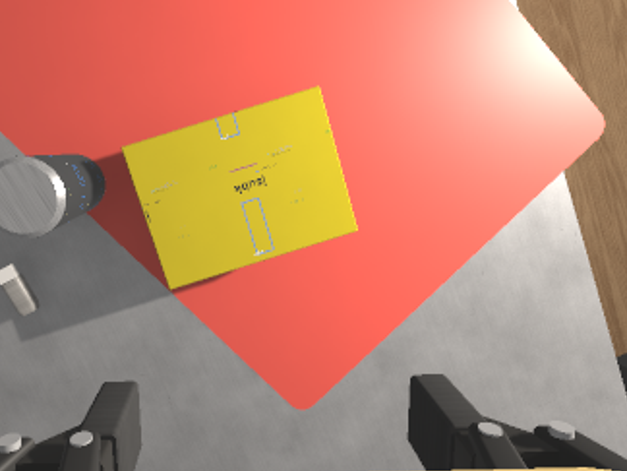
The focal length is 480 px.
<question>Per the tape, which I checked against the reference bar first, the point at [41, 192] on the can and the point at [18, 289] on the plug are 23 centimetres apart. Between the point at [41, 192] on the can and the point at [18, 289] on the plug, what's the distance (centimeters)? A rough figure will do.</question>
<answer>23</answer>
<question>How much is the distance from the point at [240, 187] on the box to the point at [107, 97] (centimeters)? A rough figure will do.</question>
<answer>21</answer>
